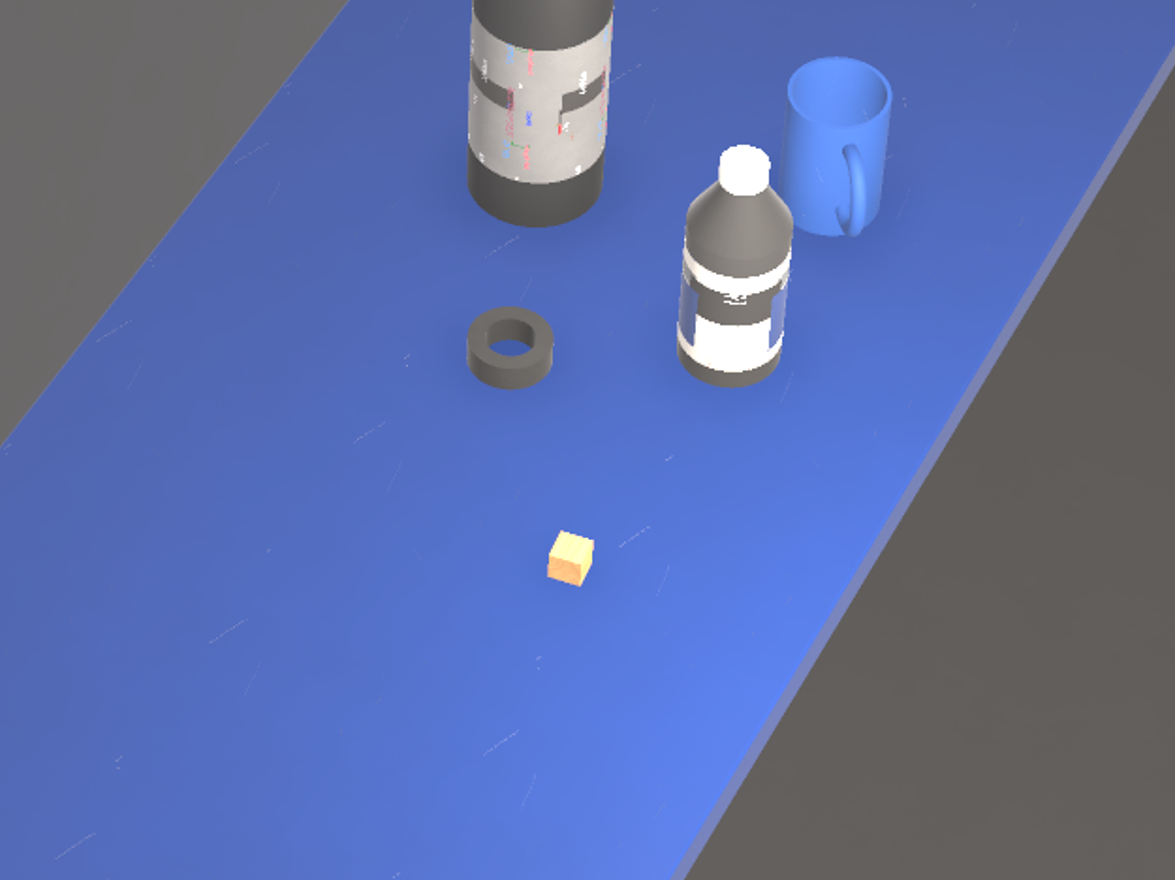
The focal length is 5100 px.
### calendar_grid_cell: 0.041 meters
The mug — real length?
approximately 0.11 meters

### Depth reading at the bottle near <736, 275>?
approximately 3.1 meters

